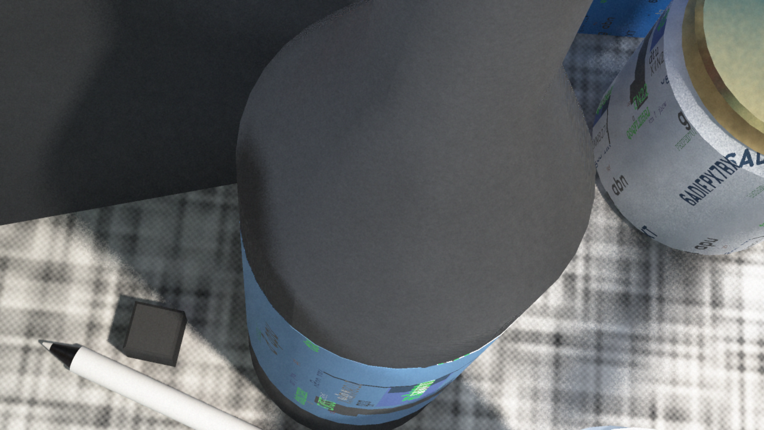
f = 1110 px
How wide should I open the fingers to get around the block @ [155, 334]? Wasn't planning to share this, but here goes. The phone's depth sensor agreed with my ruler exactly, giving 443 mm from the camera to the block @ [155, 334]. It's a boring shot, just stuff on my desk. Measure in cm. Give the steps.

Distance from the camera ≈ 44.3 cm (your figure)
Edge pixels: (128, 327), (181, 340)
Size in pixels = √((181 - 128)² + (340 - 327)²) = 55 px
True size = distance from the camera × size in pixels / focal length = 44.3 × 55 / 1110 = 2.2 cm
